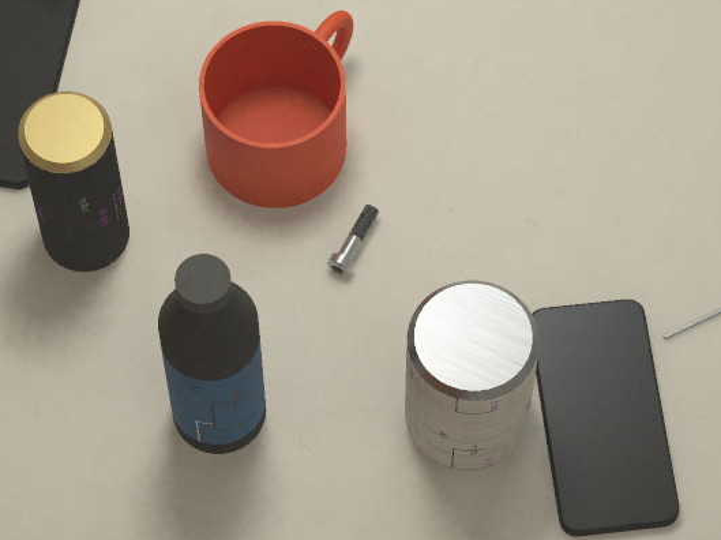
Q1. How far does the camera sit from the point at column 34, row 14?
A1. 5.6 ft

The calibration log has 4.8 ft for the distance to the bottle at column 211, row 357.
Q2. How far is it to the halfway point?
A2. 2.4 ft

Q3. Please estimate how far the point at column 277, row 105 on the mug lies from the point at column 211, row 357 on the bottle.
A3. 0.9 ft

